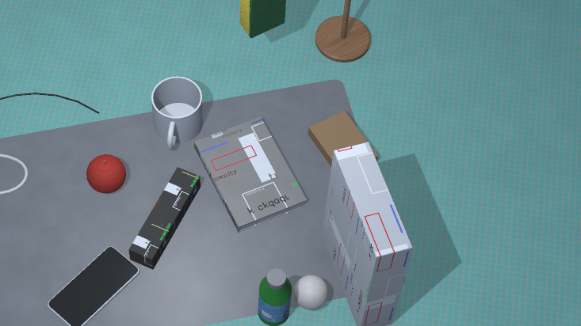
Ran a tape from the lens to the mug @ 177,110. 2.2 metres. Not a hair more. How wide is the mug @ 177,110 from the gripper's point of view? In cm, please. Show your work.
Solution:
Depth = 220.0 cm (your figure)
Endpoints: (153, 114), (202, 112)
Span in the image = sqrt((202 - 153)**2 + (114 - 112)**2) = 49 px
Focal length ~ 1290 px
Actual span = depth * span in the image / focal length = 220.0 * 49 / 1290 = 8.4 cm
